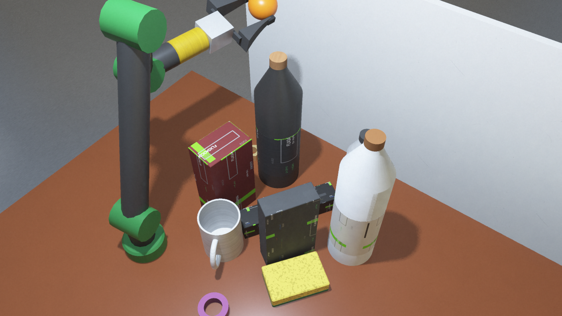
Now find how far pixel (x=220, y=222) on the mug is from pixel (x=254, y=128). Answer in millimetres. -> It comes to 280 millimeters.
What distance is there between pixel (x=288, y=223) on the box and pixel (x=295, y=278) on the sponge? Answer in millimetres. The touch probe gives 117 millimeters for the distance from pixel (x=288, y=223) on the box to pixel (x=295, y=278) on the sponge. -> 117 millimeters, as you mentioned.
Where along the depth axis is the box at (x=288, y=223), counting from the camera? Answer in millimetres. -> Depth: 775 millimeters.
